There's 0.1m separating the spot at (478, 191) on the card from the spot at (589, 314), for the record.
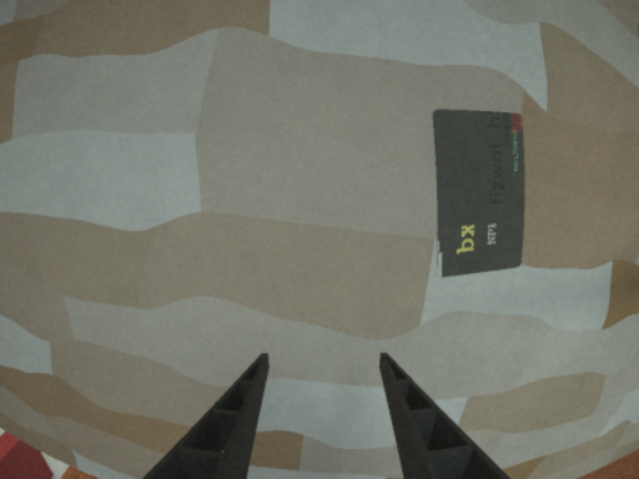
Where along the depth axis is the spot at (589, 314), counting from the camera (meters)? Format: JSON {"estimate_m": 0.126}
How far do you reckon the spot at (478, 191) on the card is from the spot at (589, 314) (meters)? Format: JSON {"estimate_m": 0.1}
